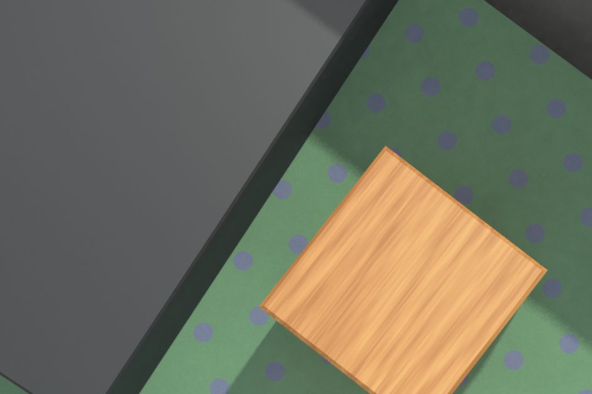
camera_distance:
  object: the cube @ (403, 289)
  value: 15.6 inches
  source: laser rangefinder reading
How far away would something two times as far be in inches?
31.2
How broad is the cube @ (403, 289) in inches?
2.2
